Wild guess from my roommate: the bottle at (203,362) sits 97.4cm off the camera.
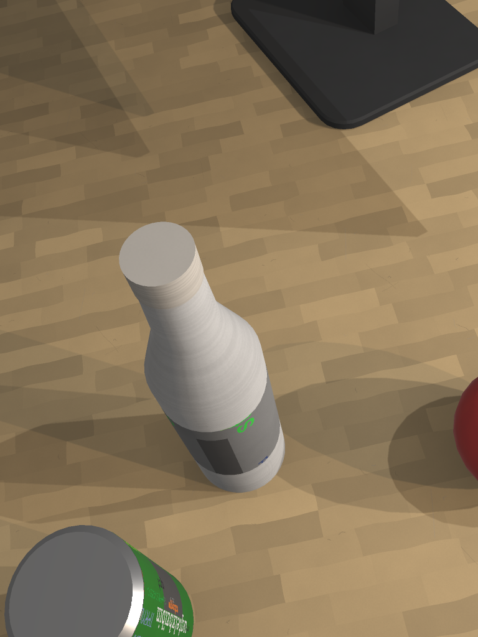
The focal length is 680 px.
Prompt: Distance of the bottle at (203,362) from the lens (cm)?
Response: 30.4

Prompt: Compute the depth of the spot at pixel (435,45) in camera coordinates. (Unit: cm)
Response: 60.7

